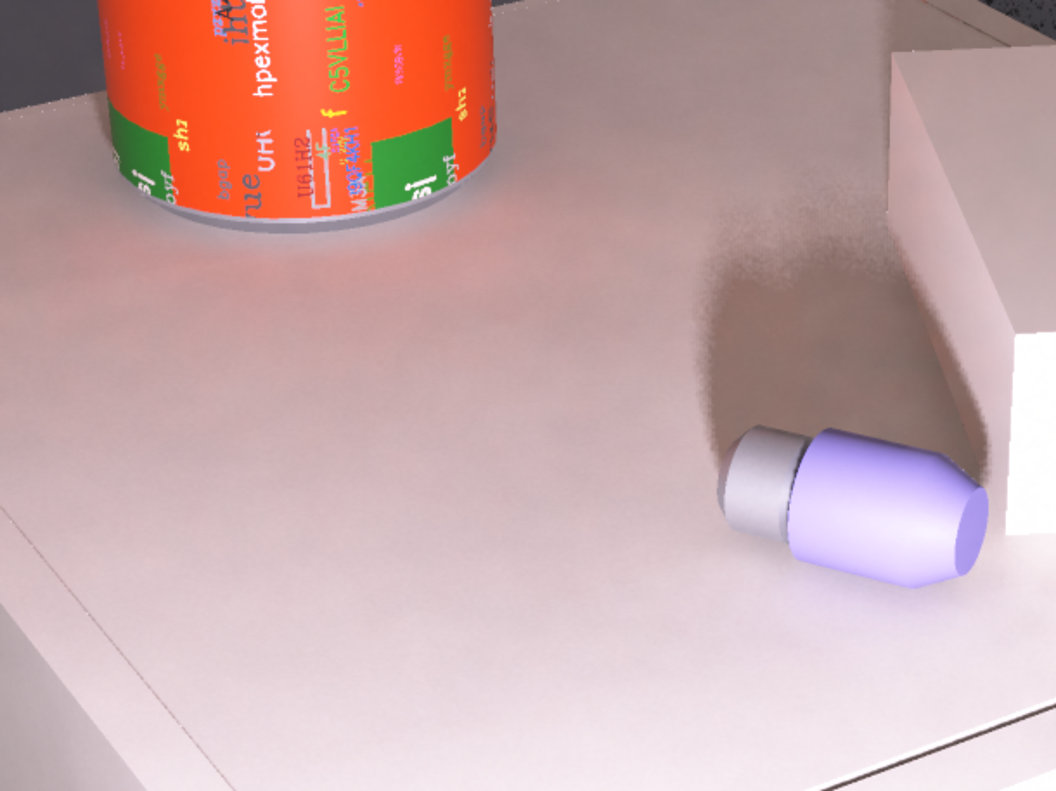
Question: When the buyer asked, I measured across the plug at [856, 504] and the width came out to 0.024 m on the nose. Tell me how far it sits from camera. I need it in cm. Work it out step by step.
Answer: Actual span = 2.4 cm (your figure)
Edges: (836, 567), (868, 436)
Span in pixels = √((868 − 836)² + (567 − 436)²) = 135 px
Focal length ≈ 3070 px
Depth = focal length × actual span ÷ span in pixels = 3070 × 2.4 ÷ 135 = 54.6 cm
